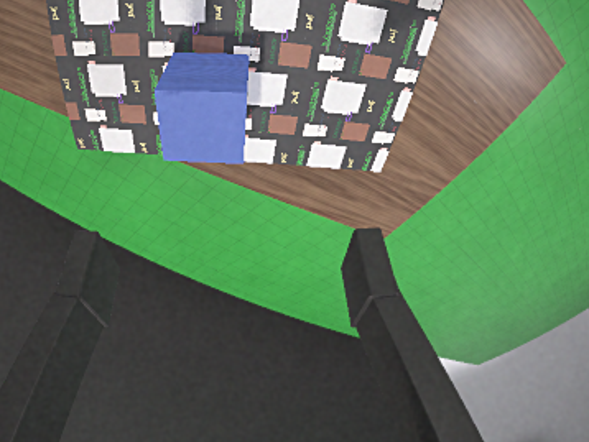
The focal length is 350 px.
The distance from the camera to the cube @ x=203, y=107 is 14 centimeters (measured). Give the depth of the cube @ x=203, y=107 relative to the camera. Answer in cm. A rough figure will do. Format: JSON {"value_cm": 14}
